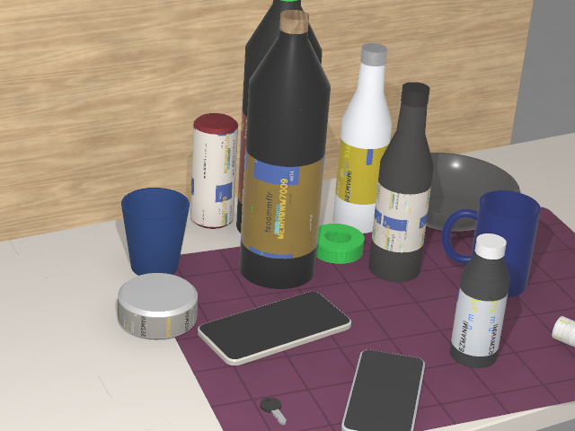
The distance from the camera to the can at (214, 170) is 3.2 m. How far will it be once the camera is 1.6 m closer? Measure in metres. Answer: 1.6 m
